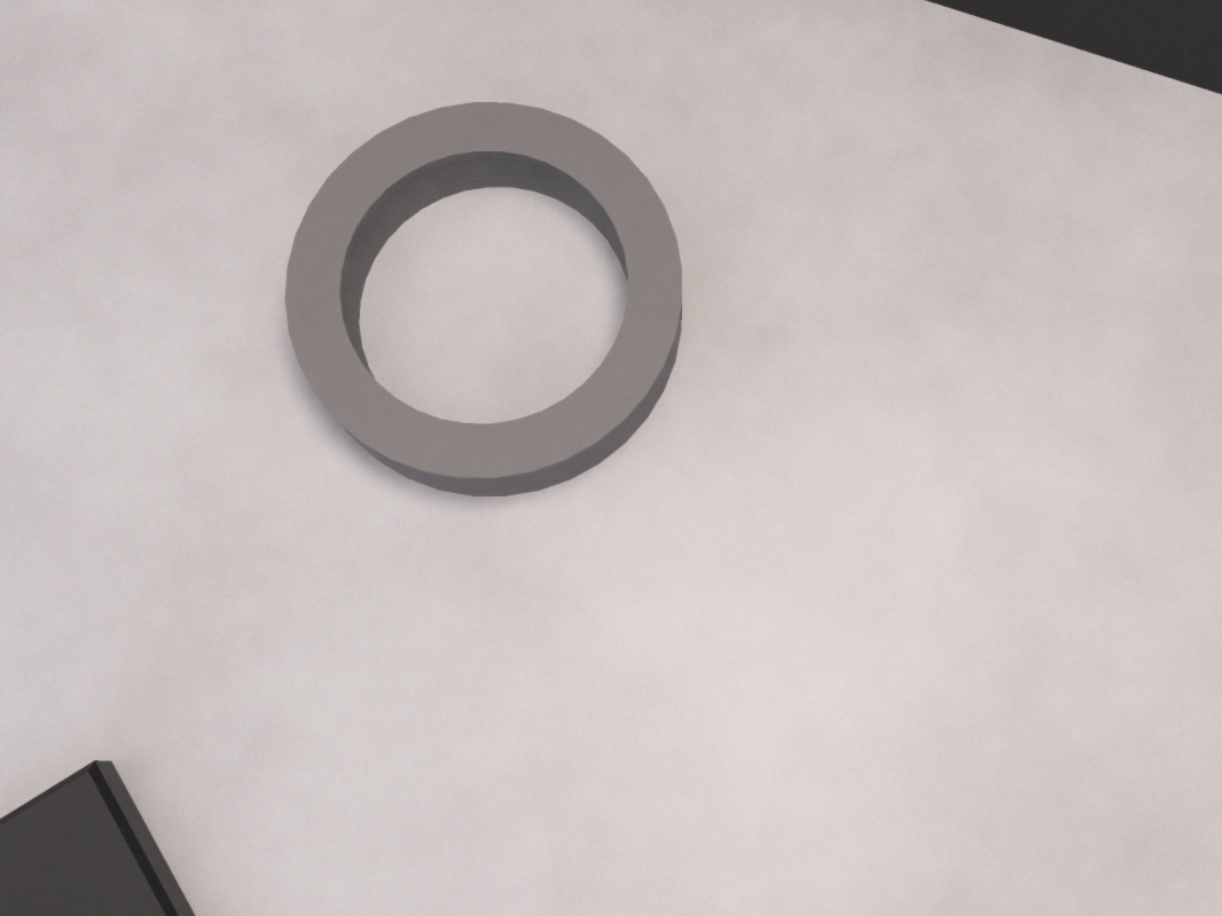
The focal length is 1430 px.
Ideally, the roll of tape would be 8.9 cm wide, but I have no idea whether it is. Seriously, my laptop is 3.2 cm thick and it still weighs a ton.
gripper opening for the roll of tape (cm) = 10.4
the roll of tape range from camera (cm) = 39.2
